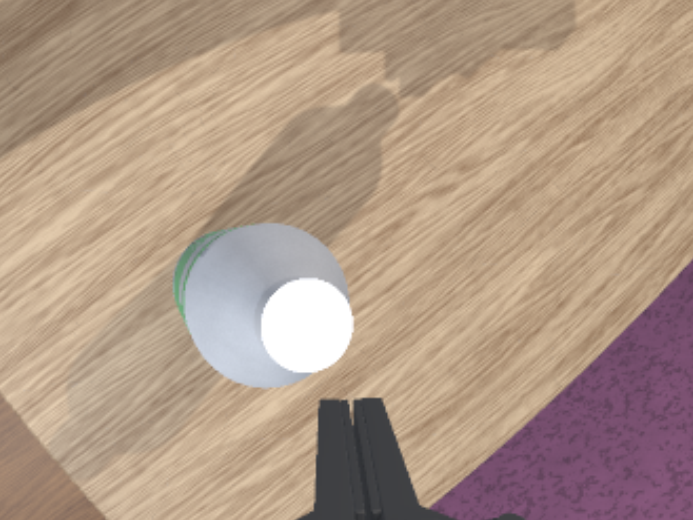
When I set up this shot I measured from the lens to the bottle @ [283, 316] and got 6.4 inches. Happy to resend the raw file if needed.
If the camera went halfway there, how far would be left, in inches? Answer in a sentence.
That would be 3.2 inches.

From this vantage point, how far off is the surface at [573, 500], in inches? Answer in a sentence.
The surface at [573, 500] is at a depth of 24.4 inches.

